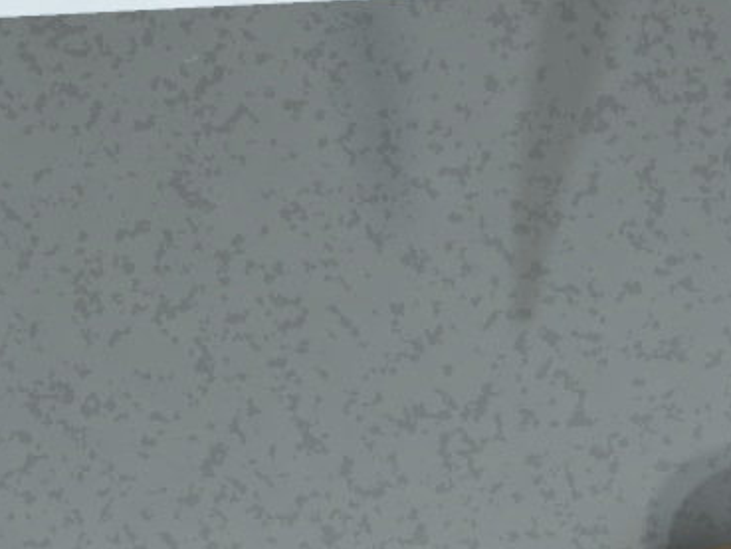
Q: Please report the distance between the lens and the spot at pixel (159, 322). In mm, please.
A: 229 mm
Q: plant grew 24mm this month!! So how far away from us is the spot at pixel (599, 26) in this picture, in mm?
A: 241 mm
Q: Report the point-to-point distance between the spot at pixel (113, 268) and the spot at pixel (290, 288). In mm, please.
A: 37 mm
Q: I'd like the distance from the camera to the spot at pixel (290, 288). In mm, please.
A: 232 mm
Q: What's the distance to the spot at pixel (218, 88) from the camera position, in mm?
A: 232 mm
